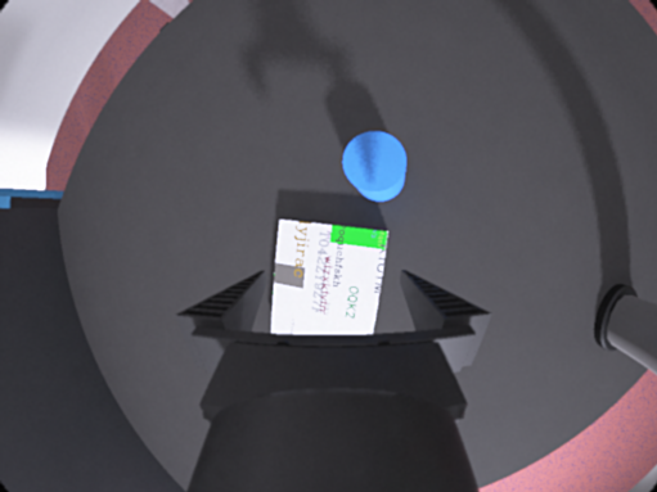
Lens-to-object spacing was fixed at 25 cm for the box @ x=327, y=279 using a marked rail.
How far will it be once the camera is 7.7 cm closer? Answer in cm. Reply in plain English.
Going by the figure you gave, it's 17.3 cm.
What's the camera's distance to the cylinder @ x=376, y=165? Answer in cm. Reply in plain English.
It's 19.6 cm away.
